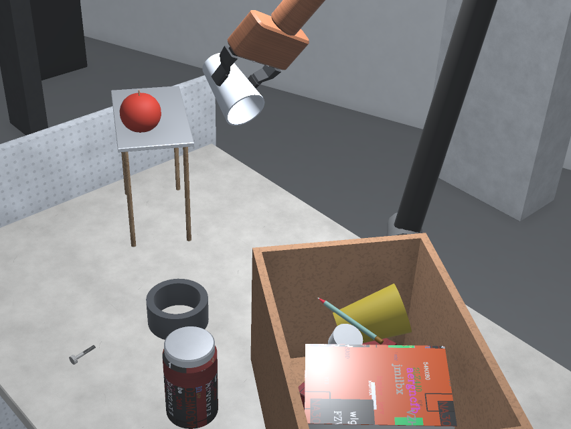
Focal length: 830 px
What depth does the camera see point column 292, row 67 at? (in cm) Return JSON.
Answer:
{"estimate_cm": 379.6}
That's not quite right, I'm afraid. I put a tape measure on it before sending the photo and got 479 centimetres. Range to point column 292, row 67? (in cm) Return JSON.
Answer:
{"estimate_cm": 479}
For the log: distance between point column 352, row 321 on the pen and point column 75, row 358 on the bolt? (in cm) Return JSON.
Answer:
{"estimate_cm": 55.8}
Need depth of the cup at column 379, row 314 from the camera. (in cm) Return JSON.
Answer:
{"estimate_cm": 147.4}
